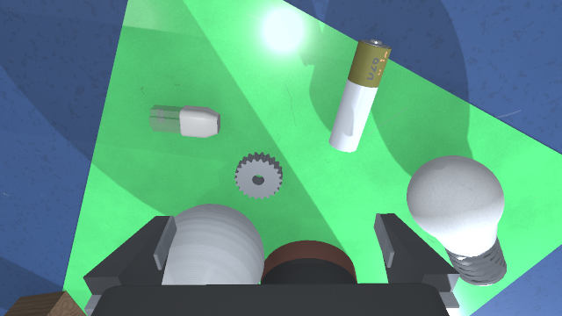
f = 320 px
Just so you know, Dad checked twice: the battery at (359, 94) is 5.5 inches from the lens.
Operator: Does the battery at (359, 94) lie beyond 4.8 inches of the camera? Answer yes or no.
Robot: Yes.
